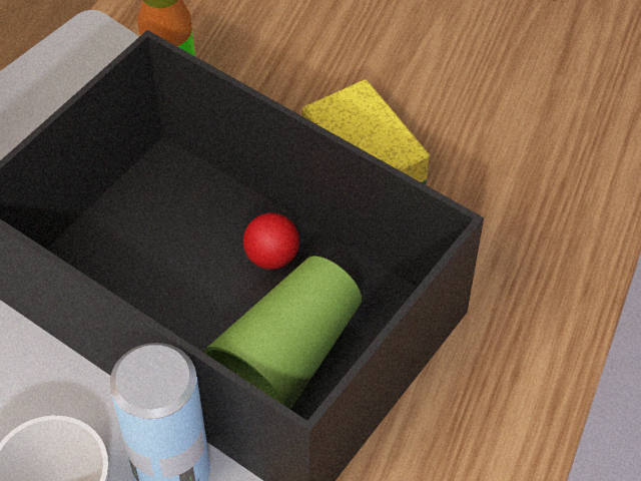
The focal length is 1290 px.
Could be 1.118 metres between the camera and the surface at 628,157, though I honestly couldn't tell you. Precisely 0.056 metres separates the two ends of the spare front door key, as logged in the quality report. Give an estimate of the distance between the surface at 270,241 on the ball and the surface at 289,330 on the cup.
That's roughly 0.1 metres.
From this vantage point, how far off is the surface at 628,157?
I'd say 1.065 metres.
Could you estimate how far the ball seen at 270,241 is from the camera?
Roughly 0.963 metres.
